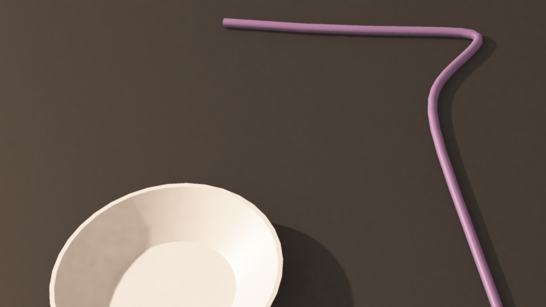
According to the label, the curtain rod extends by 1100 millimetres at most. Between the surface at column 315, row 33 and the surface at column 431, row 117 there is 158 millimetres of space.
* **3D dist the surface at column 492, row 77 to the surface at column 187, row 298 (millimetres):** 336
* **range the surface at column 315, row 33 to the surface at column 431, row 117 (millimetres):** 158
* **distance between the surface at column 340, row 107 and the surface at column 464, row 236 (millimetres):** 182
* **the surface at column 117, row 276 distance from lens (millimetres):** 1318
